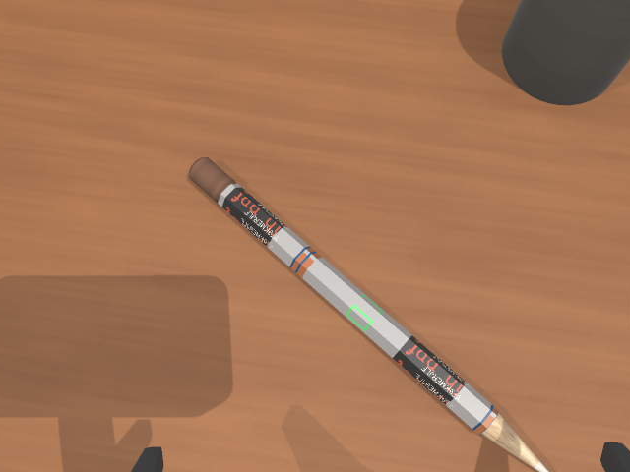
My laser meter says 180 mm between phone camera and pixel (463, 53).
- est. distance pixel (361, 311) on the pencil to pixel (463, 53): 82 mm
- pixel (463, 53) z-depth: 180 mm
